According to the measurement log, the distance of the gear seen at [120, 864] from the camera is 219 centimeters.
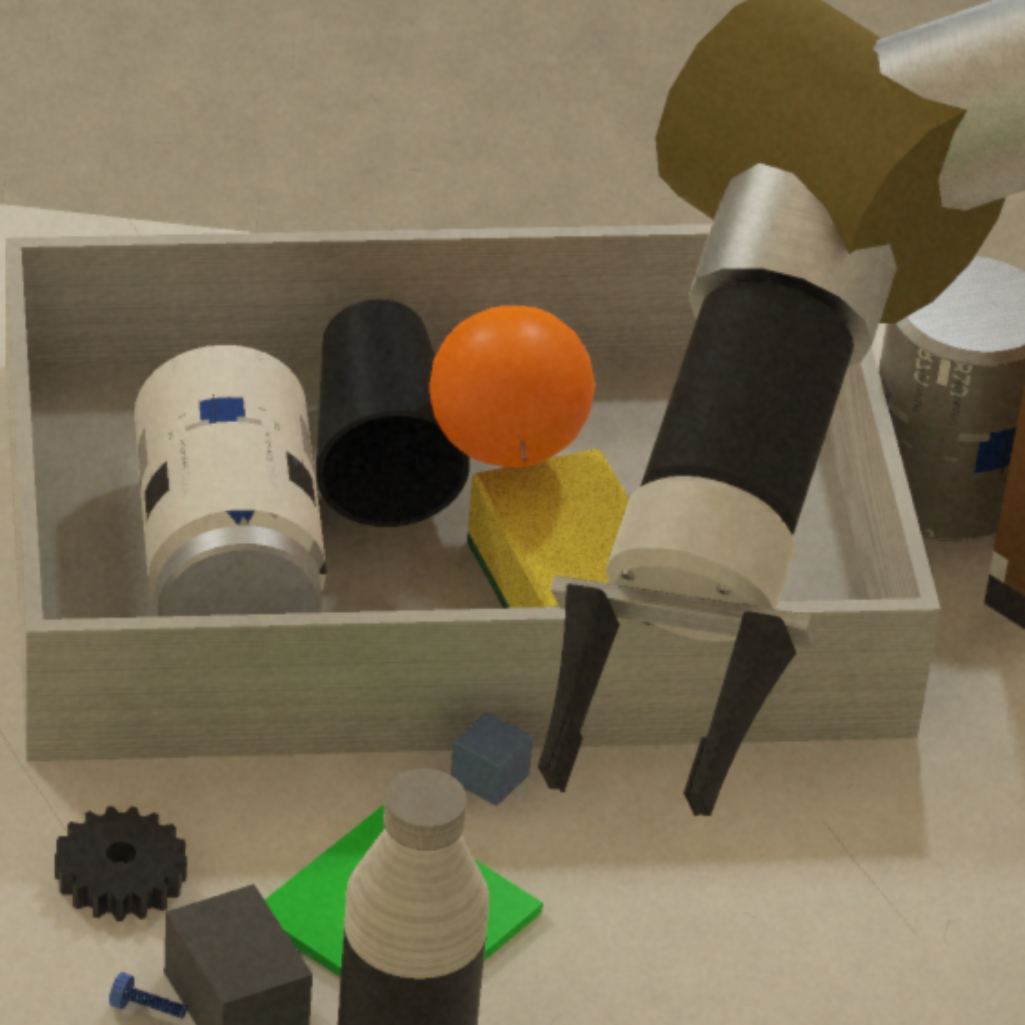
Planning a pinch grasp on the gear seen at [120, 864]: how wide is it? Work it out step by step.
Distance from the camera: about 219.0 cm (your figure)
Edge pixels: (55, 863), (186, 863)
Span in pixels = 186 - 55 = 131 px
Focal length: about 4770 px
True span = distance from the camera * span in pixels / focal length = 219.0 * 131 / 4770 = 6.0 cm
